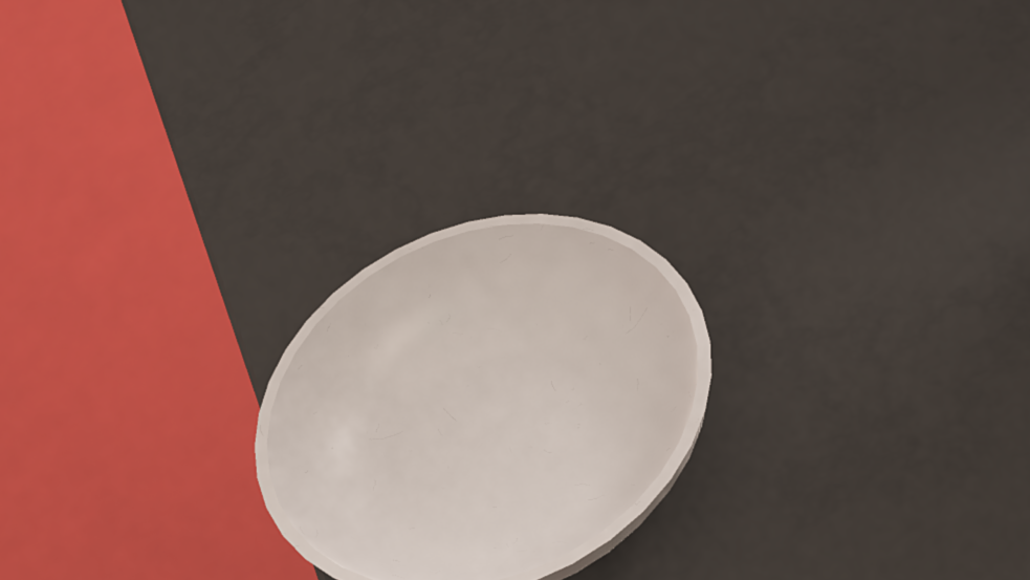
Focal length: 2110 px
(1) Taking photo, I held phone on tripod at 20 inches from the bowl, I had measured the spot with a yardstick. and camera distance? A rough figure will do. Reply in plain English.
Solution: In camera coordinates, the bowl has a depth of 20 inches.
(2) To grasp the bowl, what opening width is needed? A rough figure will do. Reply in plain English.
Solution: The bowl has a width of 4 inches.
